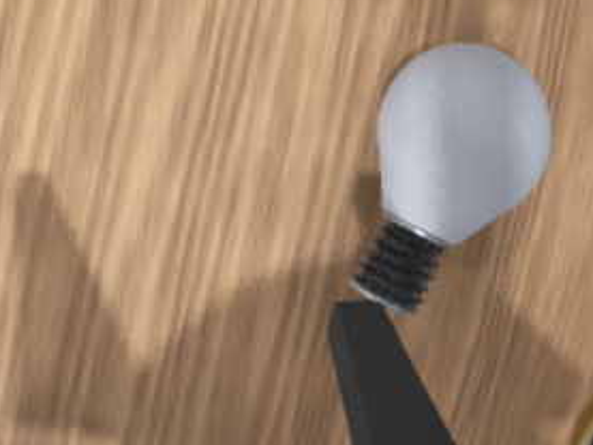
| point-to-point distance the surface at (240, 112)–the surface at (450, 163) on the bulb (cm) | 5.1 |
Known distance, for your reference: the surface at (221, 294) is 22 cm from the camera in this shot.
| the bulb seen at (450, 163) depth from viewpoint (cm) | 18.3 |
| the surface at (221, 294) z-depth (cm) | 22 |
